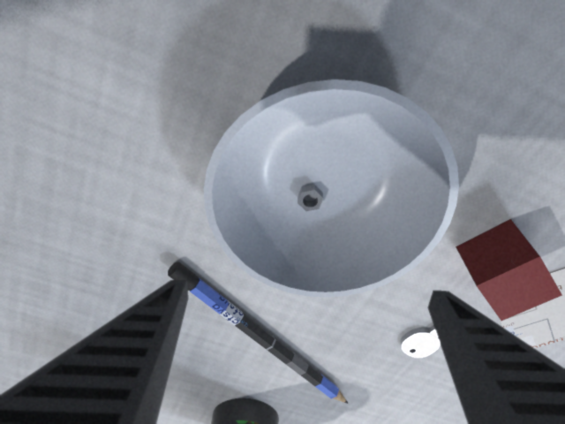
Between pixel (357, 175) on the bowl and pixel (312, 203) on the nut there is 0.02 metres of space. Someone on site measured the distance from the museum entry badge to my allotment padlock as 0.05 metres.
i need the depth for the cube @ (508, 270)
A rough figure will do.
0.15 metres.

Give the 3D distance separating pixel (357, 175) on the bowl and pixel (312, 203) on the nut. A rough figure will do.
0.02 metres.

